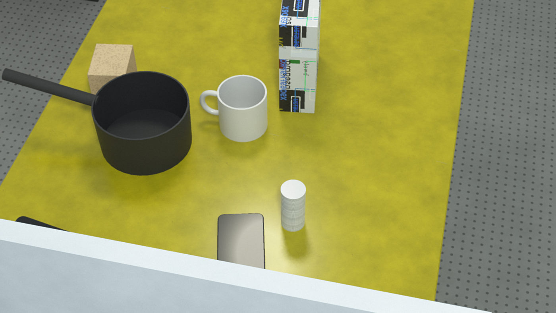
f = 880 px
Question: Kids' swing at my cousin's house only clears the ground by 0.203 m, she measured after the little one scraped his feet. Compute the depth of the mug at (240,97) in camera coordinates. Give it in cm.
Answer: 162.8

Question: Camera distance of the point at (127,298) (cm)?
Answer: 74.4

